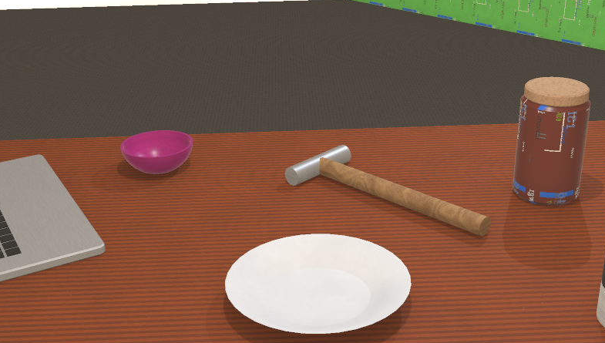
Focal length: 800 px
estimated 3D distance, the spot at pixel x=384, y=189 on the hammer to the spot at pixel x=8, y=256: 18.7 in
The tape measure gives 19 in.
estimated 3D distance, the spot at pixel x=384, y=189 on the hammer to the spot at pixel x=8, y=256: 19 in
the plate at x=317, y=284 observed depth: 35.4 in
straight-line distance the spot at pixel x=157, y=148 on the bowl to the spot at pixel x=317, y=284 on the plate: 17.7 in
